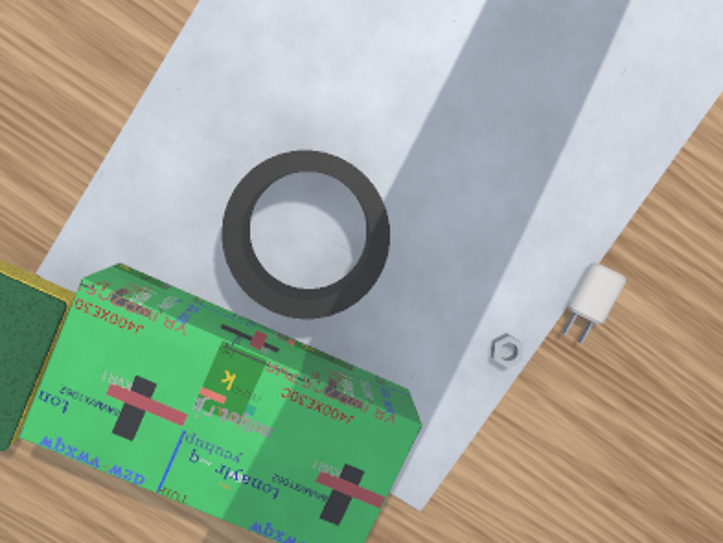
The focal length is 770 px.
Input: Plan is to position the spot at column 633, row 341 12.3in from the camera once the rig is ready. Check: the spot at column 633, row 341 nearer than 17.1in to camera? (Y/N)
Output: N
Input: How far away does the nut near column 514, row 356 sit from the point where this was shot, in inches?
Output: The depth of the nut near column 514, row 356 is 20.4in.
